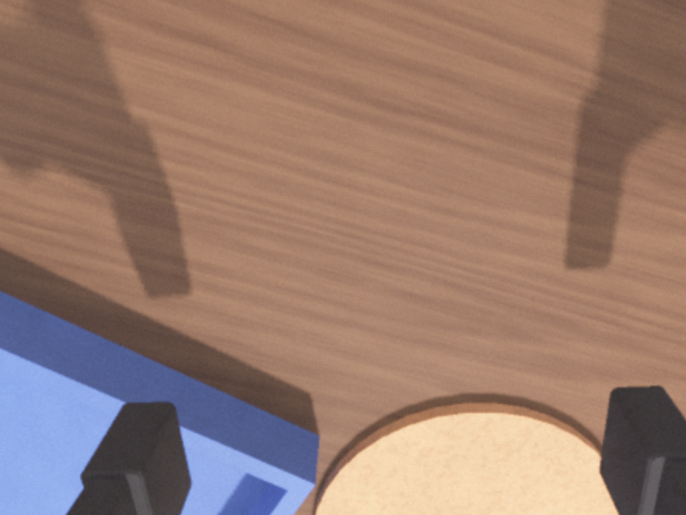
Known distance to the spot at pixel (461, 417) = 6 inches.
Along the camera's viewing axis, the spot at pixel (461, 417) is 6 inches out.
